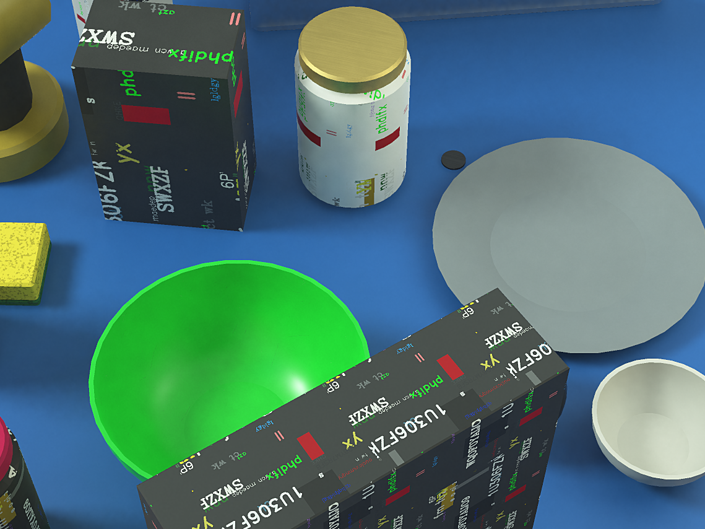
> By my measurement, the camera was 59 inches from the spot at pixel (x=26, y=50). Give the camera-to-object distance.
59 inches
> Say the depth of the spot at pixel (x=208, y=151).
~49.4 inches
